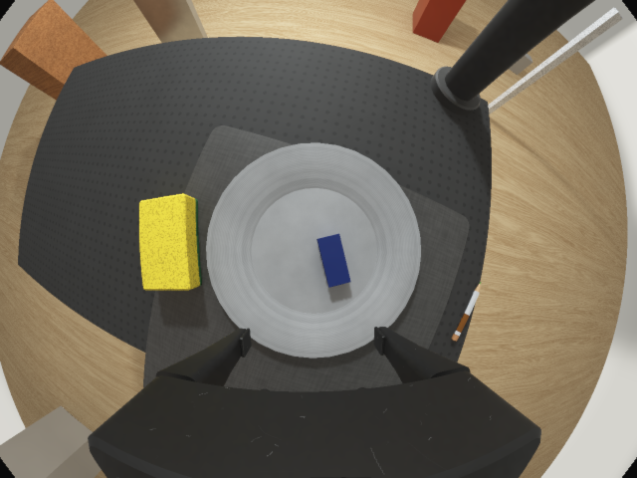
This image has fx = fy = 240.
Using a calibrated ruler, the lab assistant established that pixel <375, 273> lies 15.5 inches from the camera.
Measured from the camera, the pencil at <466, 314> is 15.7 inches away.
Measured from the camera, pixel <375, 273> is 15.5 inches away.
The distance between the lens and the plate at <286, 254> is 15.3 inches.
